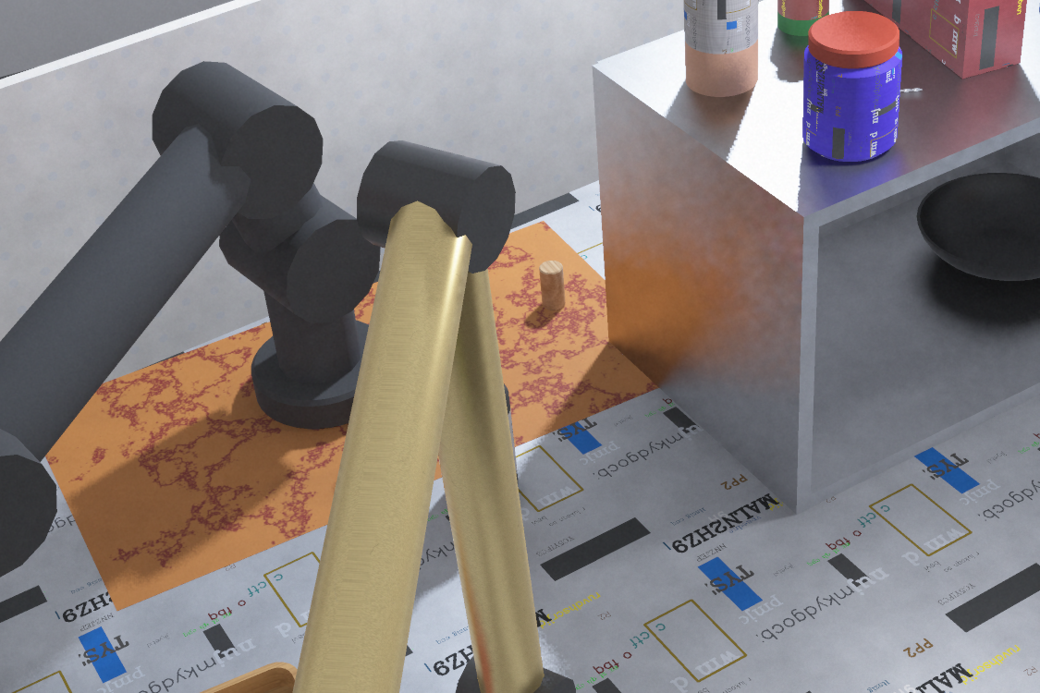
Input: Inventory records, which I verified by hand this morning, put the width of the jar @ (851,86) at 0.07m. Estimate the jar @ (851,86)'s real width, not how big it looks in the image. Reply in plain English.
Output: 0.07m
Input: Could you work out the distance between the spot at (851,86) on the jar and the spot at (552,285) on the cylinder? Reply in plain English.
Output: Straight line: 0.48m.
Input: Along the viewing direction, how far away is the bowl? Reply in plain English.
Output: Depth: 1.7m.
